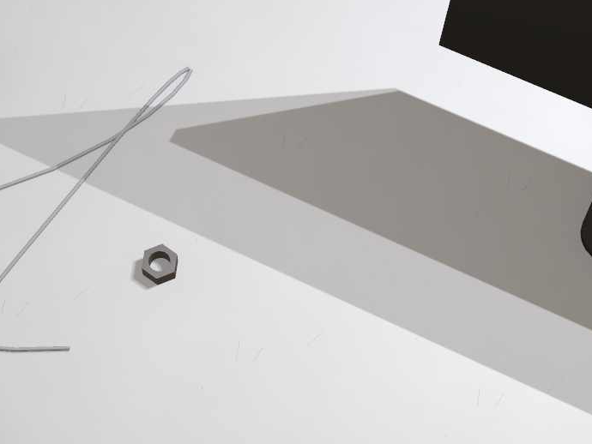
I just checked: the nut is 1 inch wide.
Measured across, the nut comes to 1 inch.
